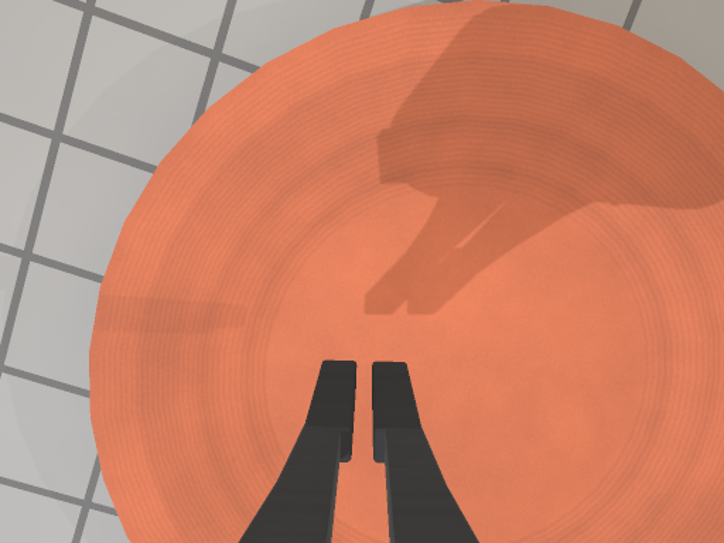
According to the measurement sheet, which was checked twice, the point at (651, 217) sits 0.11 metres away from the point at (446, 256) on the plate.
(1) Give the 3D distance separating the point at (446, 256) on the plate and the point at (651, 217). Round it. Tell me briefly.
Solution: It's 0.11 metres.
